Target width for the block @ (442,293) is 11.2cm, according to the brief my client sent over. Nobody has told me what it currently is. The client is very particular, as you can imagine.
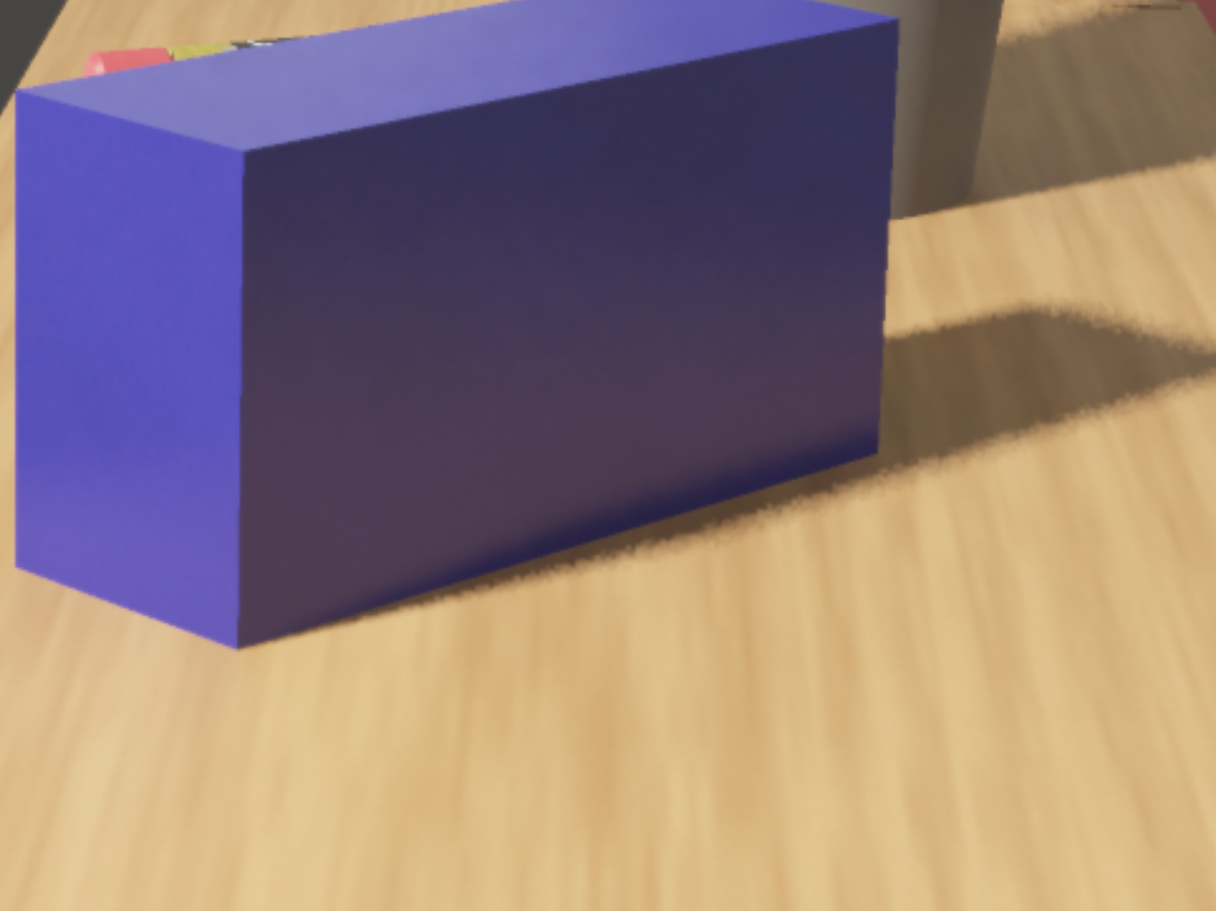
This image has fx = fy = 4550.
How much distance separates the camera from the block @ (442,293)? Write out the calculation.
Physical span ~ 6.2 cm
Edges: (409, 21), (507, 567)
Span in the image = sqrt((507 - 409)**2 + (567 - 21)**2) = 555 px
Depth = focal length * physical span / span in the image = 4550 * 6.2 / 555 = 50.8 cm
